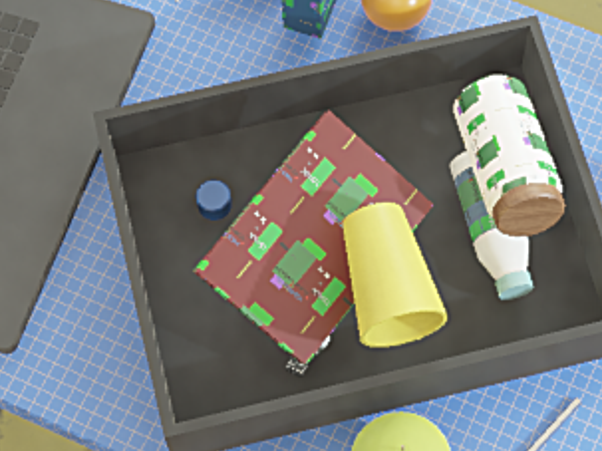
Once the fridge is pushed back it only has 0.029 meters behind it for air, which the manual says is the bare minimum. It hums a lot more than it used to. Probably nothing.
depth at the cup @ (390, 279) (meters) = 1.3
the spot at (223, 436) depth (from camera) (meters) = 1.34
